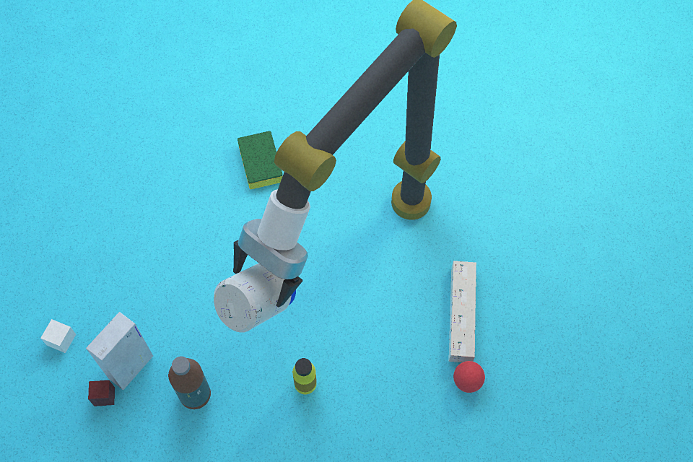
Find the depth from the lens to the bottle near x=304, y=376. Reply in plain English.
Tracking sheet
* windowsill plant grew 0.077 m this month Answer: The bottle near x=304, y=376 sits about 1.67 m away.
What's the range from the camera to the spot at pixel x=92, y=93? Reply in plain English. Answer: About 2.04 m.
